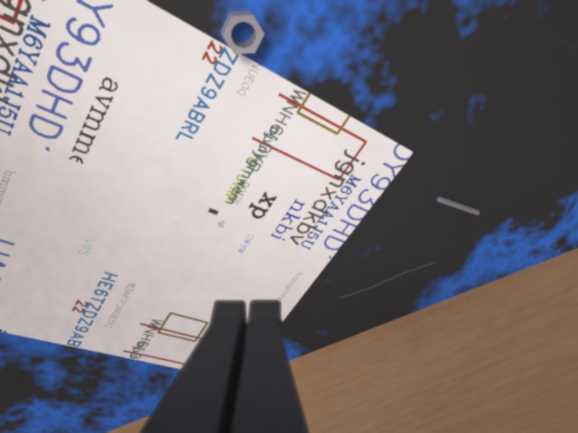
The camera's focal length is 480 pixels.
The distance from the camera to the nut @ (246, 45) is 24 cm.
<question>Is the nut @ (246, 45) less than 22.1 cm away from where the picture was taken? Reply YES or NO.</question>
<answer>NO.</answer>
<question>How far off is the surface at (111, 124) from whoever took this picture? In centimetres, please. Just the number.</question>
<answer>25.5</answer>
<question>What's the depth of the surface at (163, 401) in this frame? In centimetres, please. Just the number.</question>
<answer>8.6</answer>
